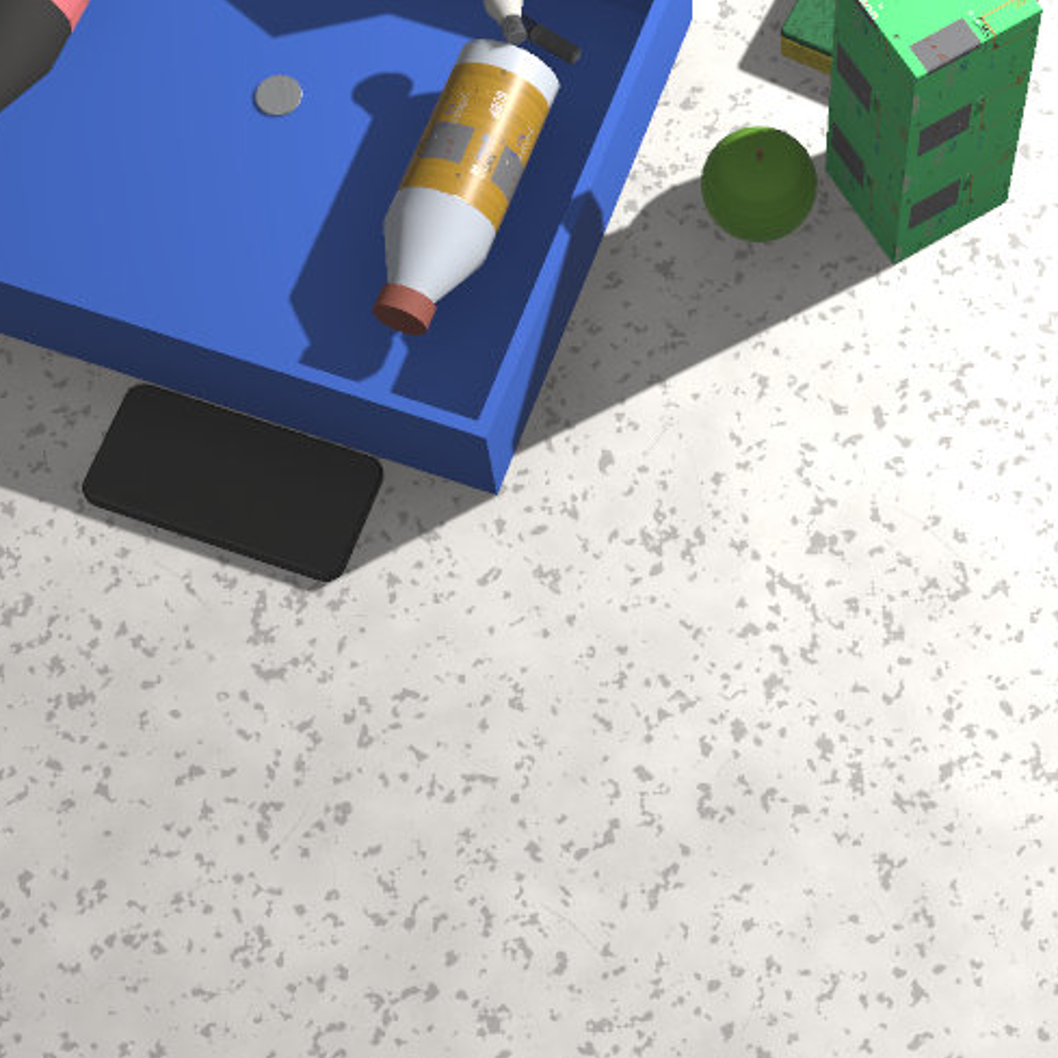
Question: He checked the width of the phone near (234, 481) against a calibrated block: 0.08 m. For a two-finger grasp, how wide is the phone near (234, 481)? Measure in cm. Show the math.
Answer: Actual span ≈ 8.0 cm (given)
No estimate is needed, so the answer is 8.0 cm.
